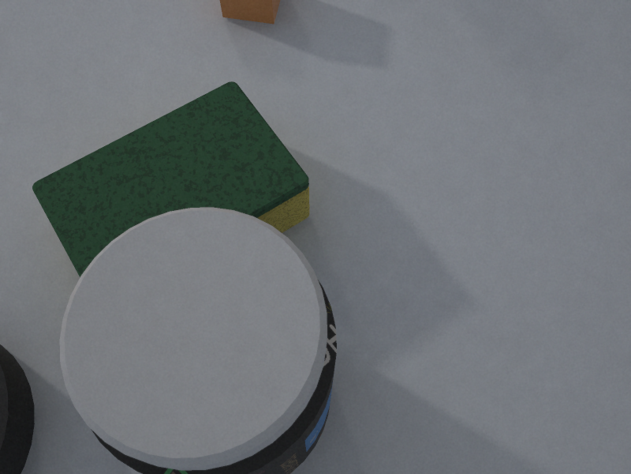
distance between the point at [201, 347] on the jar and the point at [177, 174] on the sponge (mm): 120
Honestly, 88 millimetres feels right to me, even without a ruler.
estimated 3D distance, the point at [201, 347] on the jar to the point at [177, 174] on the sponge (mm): 120
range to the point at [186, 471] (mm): 164
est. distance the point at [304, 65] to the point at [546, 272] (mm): 166
